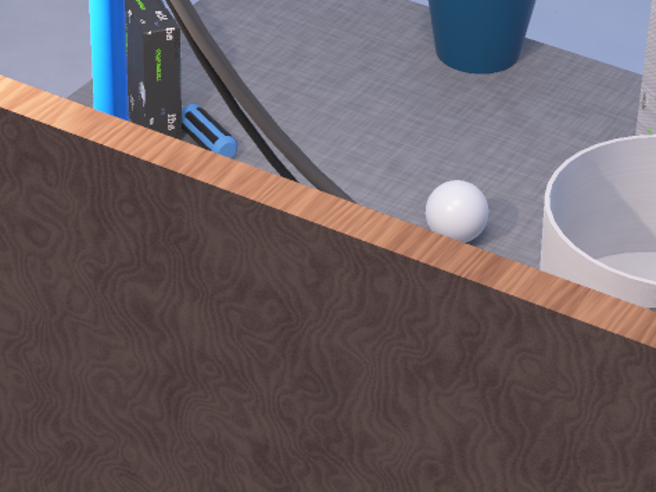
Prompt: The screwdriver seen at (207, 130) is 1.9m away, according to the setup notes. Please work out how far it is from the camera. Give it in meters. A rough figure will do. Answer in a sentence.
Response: The depth is 1.9m.

